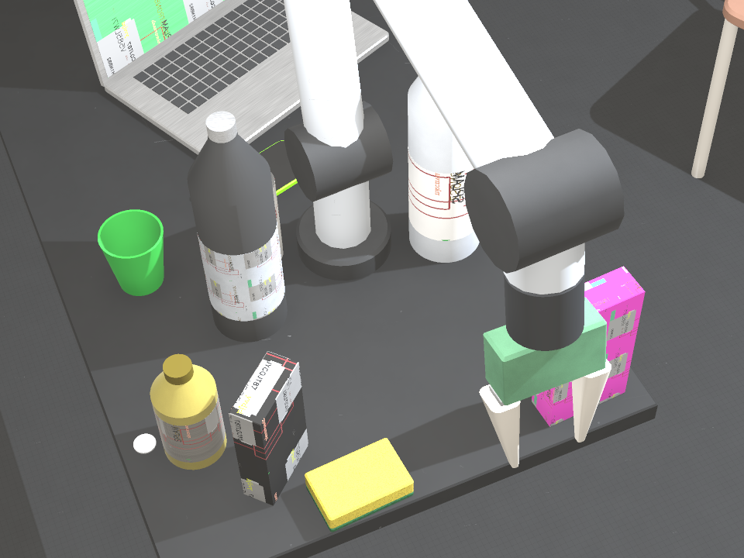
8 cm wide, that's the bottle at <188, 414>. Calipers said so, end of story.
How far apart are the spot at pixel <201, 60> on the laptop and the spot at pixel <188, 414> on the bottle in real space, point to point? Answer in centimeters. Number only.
77

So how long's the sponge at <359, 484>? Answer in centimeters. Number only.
12

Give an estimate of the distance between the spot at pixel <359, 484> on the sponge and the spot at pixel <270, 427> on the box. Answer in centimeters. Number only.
16

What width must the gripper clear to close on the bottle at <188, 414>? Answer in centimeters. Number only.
8

